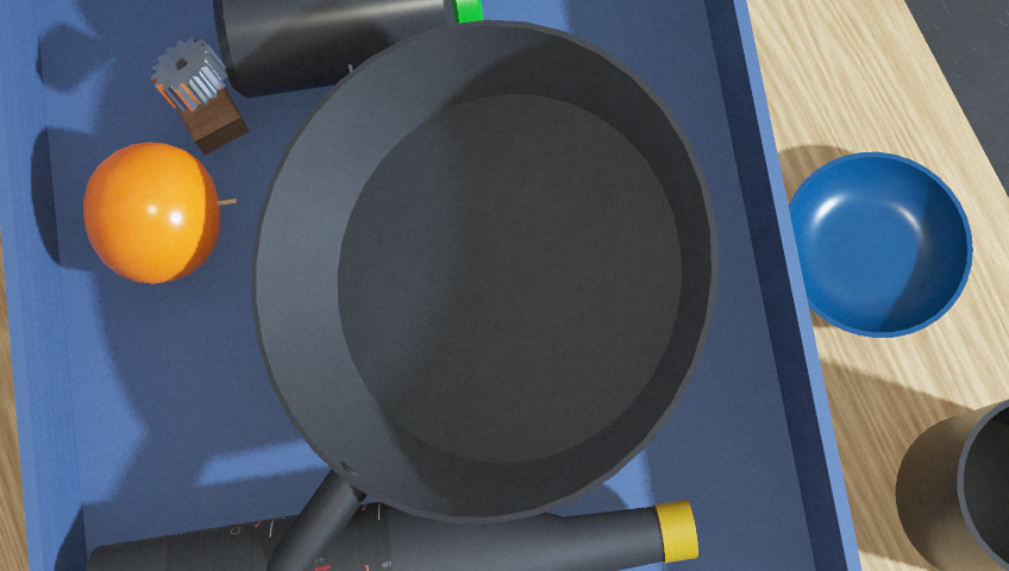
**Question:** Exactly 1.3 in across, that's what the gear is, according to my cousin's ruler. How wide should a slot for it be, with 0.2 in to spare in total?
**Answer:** 1.5 in.

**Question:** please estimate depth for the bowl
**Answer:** 29 in.

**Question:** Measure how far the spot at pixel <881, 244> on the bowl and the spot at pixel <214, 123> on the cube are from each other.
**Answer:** 14.3 in.

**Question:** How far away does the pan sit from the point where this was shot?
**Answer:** 26.1 in.

